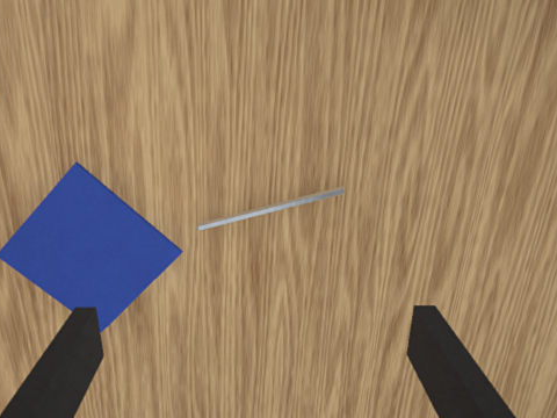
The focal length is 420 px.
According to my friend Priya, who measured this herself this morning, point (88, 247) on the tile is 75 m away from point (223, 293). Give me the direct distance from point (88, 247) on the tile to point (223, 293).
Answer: That 75 m doesn't fit this picture. I'd estimate 75mm.
